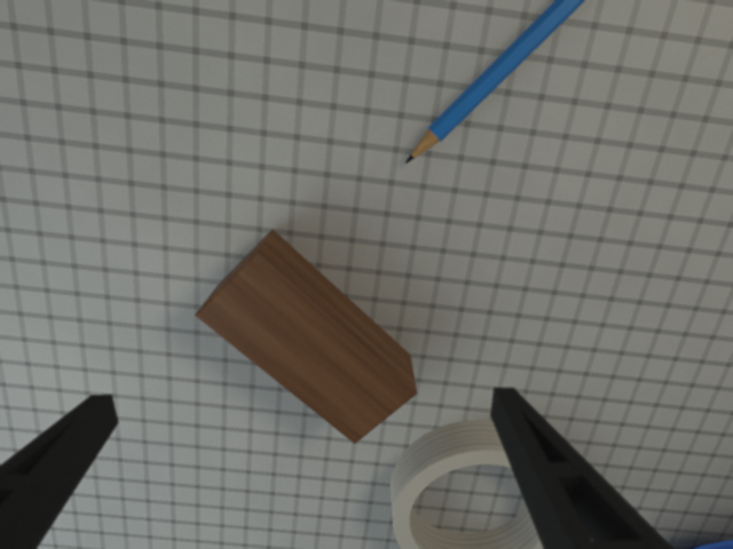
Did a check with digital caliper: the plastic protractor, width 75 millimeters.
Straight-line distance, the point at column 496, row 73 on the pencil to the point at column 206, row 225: 143 millimeters.
